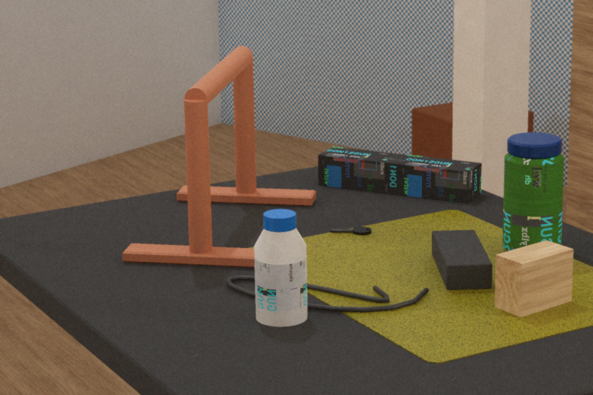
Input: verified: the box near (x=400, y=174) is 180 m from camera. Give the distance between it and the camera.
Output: Roughly 184 centimeters. The 180 m figure must have the wrong number or unit.
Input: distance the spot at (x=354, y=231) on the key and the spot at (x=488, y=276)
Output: I'd say 22 centimeters.
